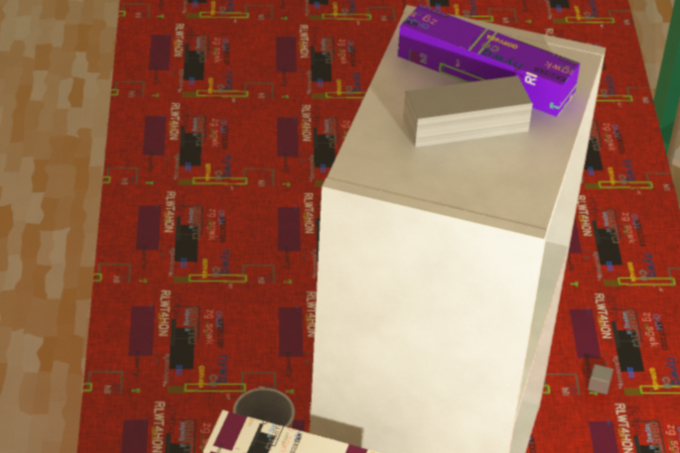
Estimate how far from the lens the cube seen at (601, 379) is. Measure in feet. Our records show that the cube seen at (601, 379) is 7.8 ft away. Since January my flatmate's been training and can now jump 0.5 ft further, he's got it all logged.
Depth: 7.8 ft.
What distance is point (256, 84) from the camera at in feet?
9.3 ft from the camera.
